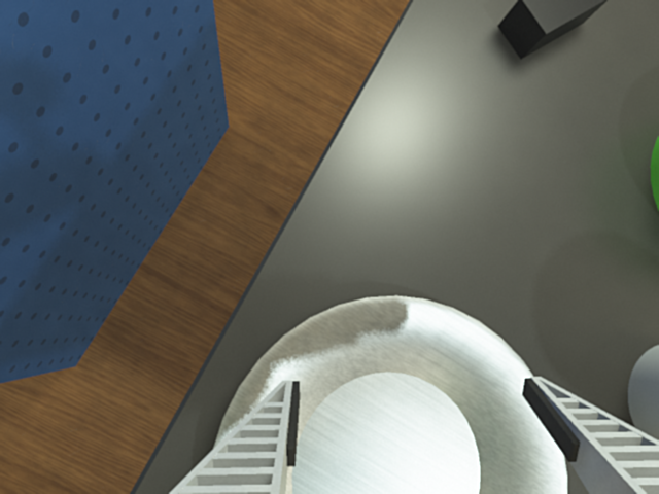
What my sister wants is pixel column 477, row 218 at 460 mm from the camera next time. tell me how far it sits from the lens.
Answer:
220 mm
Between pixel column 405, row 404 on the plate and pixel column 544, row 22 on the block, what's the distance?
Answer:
198 mm
